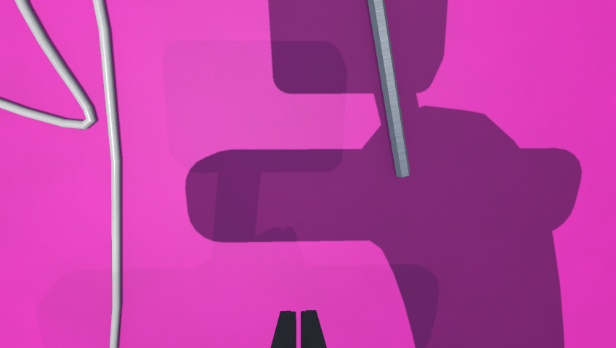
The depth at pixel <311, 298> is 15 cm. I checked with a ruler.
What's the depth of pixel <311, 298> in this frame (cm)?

15 cm

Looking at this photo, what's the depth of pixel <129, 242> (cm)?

13.9 cm

